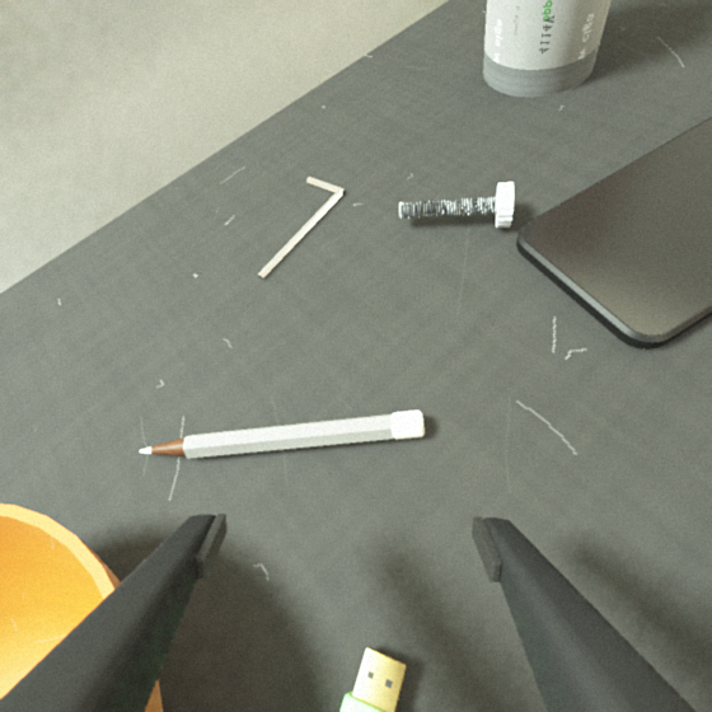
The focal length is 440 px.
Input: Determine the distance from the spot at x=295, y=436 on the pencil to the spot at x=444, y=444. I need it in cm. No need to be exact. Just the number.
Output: 5
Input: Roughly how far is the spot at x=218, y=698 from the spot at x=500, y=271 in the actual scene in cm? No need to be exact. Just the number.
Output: 19
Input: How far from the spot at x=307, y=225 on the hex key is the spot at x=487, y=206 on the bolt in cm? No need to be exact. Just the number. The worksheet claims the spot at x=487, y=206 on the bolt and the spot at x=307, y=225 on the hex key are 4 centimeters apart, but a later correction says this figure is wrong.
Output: 9
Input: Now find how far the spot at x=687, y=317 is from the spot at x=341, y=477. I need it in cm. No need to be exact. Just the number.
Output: 14
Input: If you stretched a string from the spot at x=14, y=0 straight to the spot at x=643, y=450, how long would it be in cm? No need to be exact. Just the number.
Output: 52
